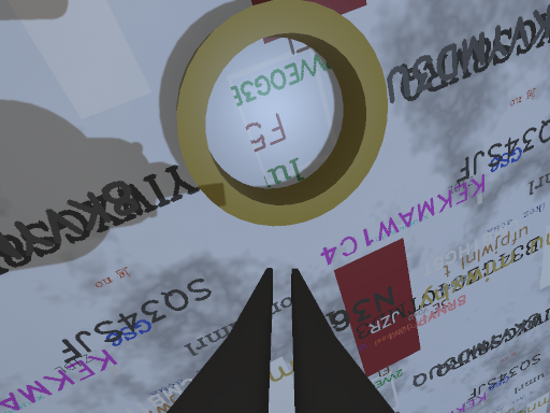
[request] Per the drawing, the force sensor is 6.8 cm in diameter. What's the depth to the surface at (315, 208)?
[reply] Somewhere near 16.5 cm.
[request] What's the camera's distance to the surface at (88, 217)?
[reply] Around 16 cm.
